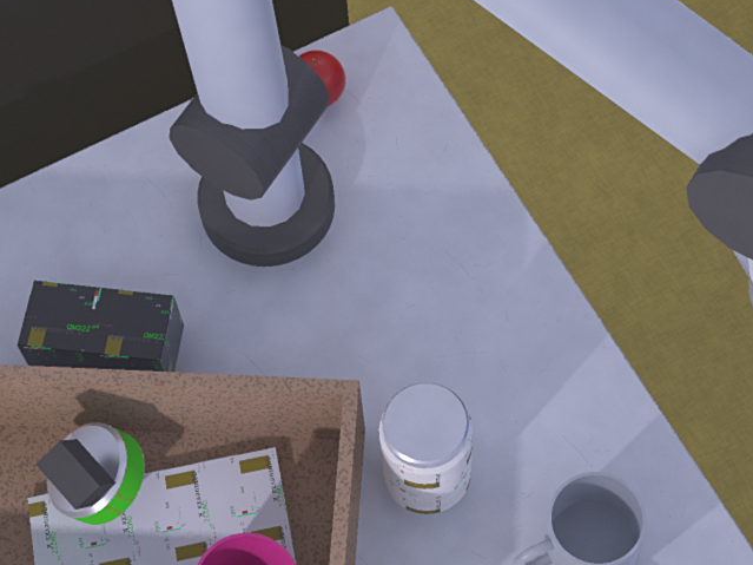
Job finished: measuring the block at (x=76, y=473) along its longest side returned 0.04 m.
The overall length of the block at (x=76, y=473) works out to 0.04 m.
